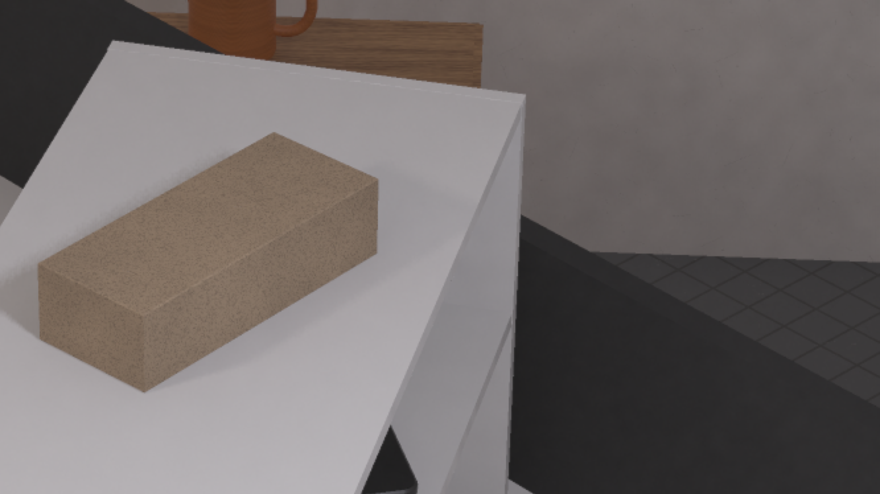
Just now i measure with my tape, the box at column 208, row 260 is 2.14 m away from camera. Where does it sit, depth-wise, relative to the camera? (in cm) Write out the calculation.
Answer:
Depth = 214.0 cm (your figure)
No estimate is needed, so the answer is 214.0 cm.
